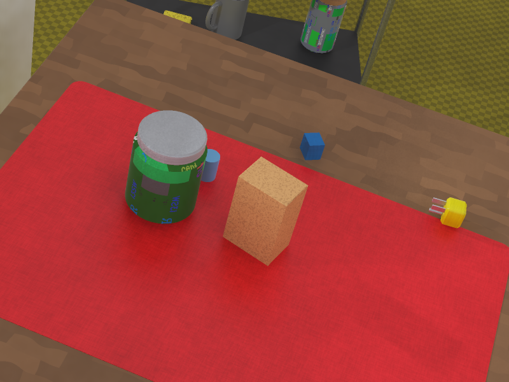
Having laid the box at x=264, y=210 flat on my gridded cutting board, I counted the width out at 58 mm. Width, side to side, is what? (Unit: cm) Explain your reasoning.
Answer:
Real span ~ 5.8 cm (your figure)
No estimate is needed, so the answer is 5.8 cm.
